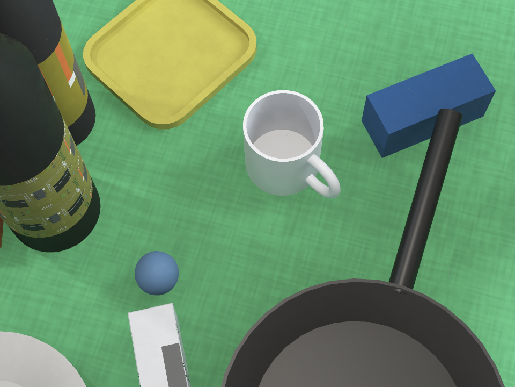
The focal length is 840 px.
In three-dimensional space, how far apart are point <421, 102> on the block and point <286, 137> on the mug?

13.5 cm.

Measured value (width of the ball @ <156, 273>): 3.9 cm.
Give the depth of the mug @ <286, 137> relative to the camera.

83.7 cm.

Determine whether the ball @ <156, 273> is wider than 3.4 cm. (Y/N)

Y.

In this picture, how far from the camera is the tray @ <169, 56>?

87.7 cm.

